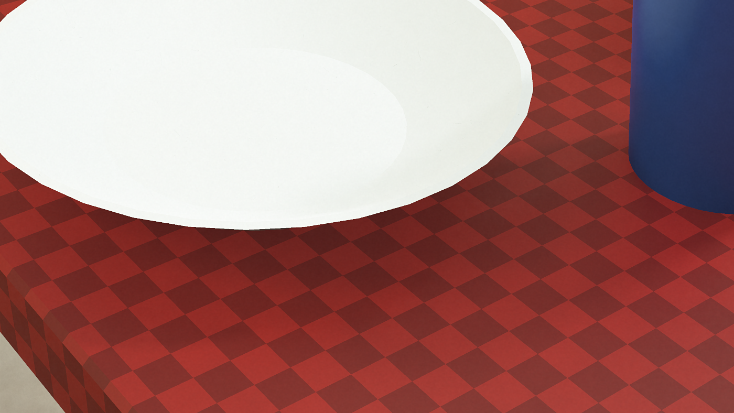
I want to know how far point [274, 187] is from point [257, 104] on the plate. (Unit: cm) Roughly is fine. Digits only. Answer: 4
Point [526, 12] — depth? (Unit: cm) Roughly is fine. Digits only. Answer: 45
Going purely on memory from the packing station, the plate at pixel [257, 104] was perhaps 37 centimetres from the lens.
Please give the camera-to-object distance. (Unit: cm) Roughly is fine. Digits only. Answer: 39
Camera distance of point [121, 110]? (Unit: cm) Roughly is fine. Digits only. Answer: 38
